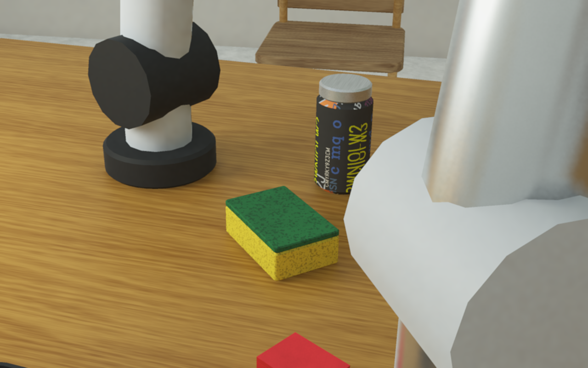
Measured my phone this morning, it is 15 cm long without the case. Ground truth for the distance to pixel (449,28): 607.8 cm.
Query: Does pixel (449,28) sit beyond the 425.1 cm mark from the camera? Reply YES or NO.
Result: YES
